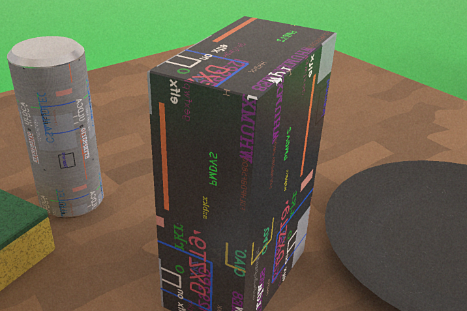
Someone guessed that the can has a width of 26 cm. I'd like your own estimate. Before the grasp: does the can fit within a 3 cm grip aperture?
no

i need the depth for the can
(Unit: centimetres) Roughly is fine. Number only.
38

